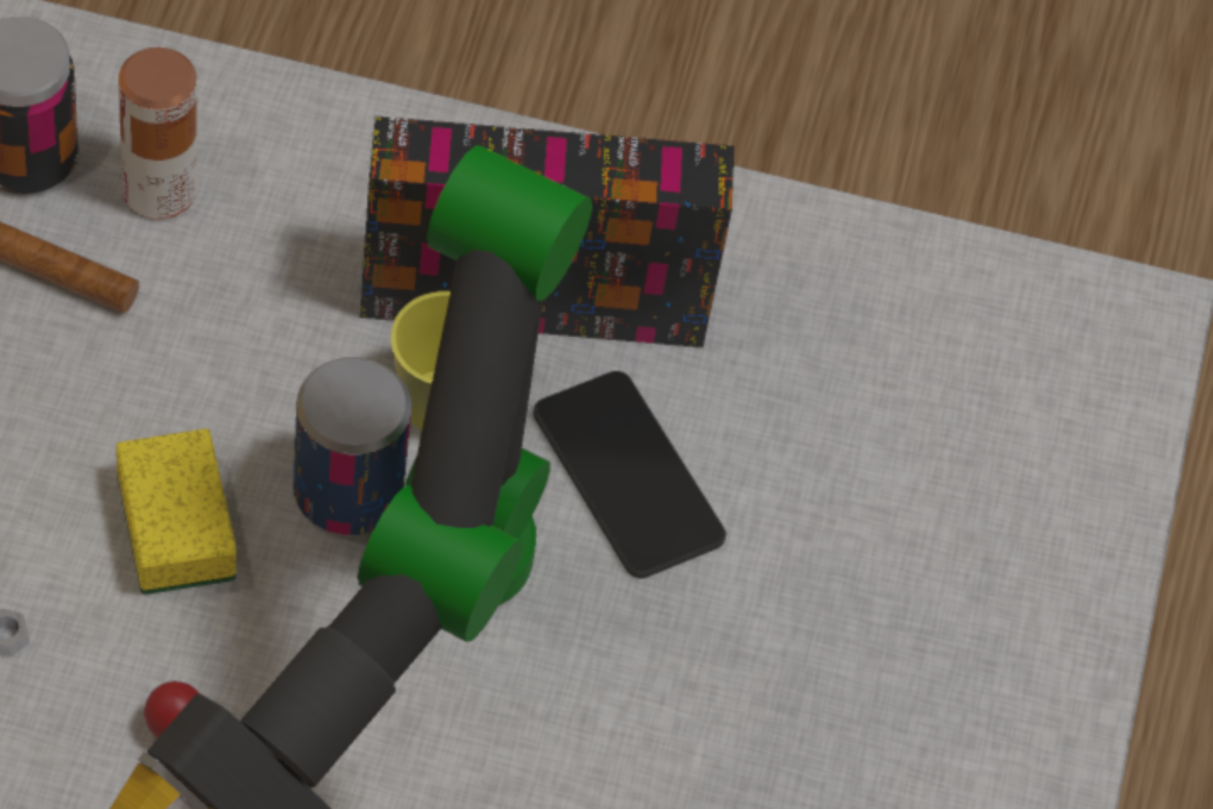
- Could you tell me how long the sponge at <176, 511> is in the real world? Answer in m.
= 0.1
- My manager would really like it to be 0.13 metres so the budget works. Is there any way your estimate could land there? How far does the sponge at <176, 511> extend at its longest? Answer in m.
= 0.1
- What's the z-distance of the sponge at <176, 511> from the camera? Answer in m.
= 2.34
